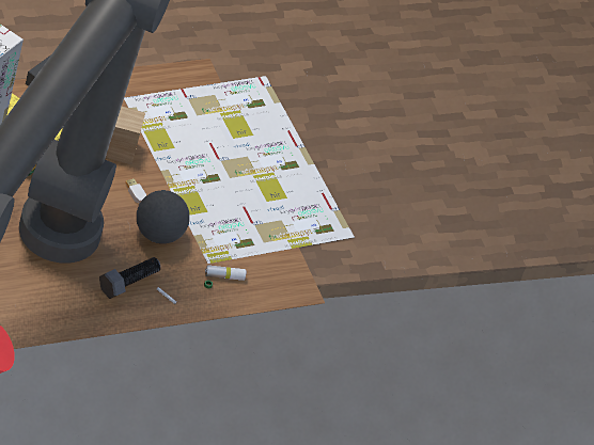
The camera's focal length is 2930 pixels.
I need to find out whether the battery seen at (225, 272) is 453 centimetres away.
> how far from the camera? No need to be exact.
About 370 centimetres
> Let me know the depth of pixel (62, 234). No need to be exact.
About 365 centimetres
